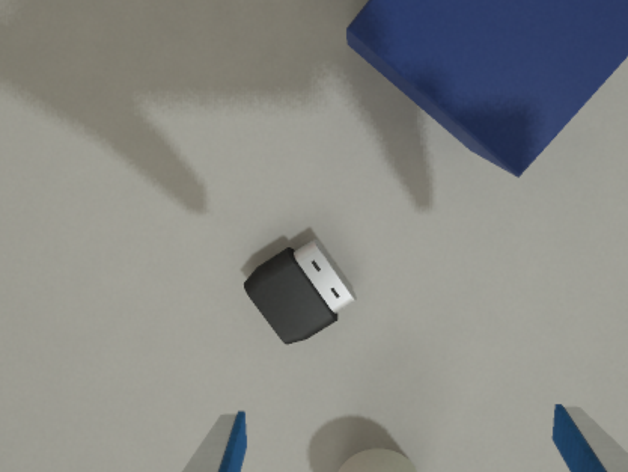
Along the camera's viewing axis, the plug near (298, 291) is 6.5 inches out.
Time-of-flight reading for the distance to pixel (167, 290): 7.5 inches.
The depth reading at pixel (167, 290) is 7.5 inches.
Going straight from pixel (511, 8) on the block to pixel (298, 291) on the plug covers 4.1 inches.
